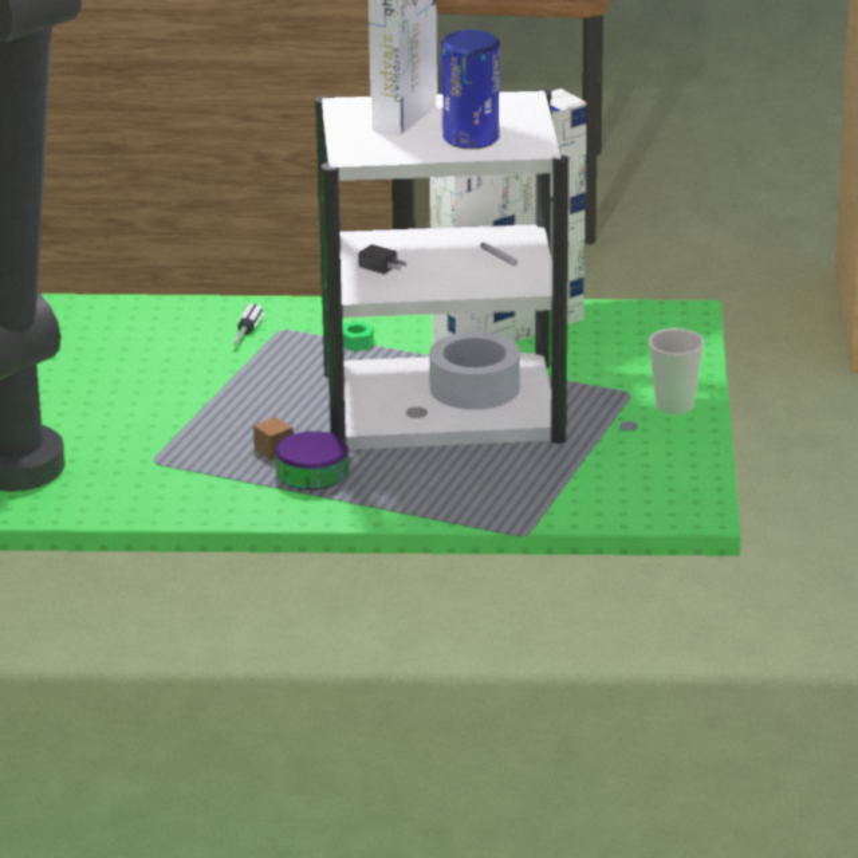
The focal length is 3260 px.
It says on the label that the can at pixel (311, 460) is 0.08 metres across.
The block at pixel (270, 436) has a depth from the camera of 3.6 metres.
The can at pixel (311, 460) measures 0.08 metres across.
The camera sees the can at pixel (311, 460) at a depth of 3.55 metres.
